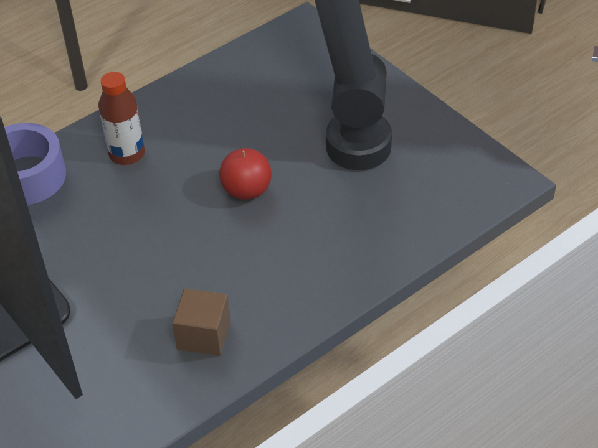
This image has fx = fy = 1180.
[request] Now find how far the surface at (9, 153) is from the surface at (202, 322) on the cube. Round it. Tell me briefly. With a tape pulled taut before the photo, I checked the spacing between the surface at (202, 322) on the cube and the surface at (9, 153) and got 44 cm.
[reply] I get 44 cm.
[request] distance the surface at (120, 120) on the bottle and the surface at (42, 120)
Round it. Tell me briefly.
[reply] I get 107 cm.
